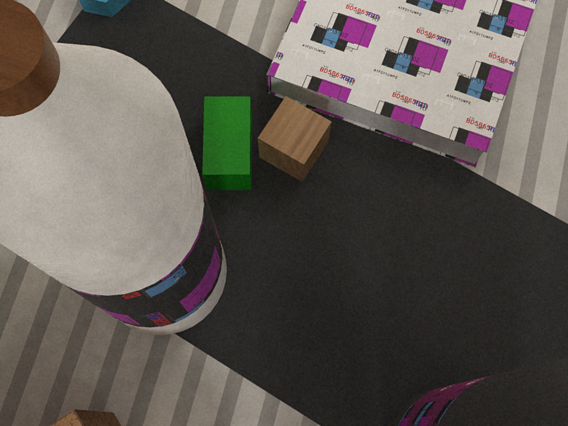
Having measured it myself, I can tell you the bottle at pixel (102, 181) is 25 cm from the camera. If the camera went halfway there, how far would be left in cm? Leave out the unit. 12.5
